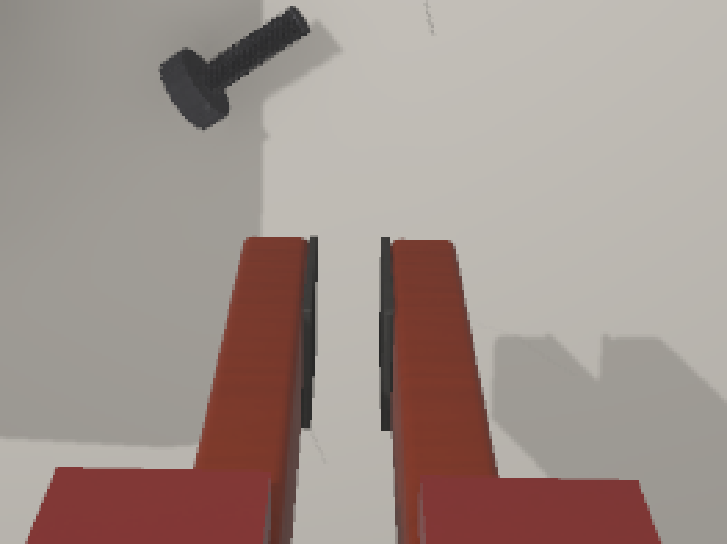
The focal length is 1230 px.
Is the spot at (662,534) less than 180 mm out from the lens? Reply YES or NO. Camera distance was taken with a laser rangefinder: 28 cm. NO
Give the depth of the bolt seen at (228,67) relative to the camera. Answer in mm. around 226 mm
